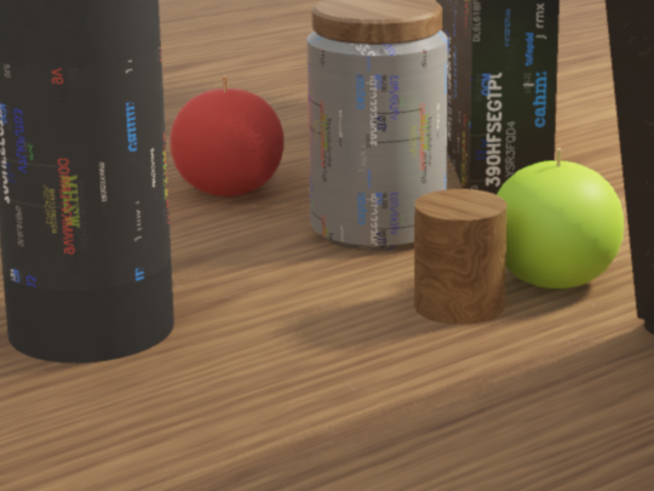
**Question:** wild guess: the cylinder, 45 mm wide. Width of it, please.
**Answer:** 49 mm

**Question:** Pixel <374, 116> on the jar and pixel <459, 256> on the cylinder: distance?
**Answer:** 121 mm

